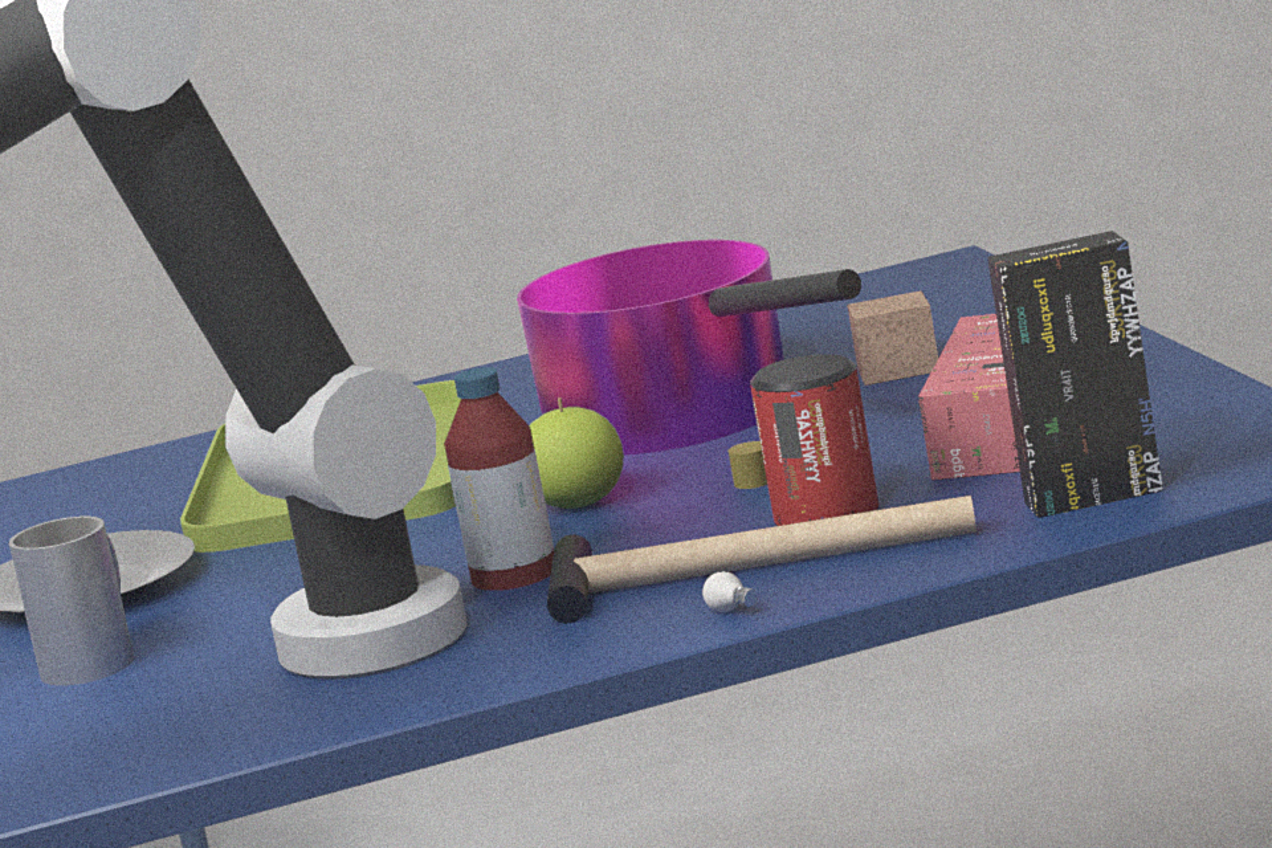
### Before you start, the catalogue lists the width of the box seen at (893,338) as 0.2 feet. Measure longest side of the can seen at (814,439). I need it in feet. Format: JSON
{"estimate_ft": 0.4}

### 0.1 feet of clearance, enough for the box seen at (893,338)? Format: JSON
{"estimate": false}

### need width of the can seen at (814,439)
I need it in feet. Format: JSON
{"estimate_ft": 0.2}

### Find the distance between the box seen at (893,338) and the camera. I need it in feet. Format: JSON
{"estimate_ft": 8.9}

